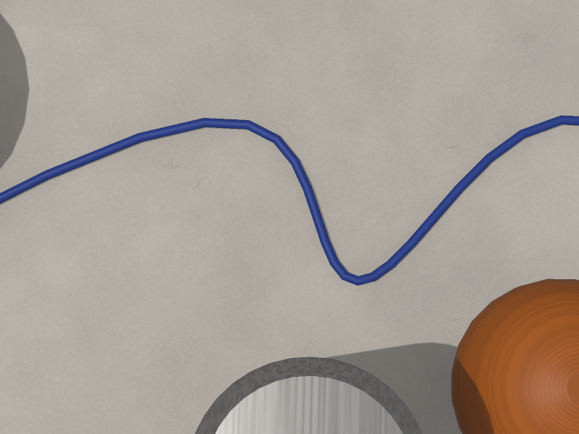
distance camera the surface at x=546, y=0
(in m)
0.411
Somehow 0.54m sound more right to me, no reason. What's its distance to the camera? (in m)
0.411
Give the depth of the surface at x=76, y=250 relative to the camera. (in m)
0.401
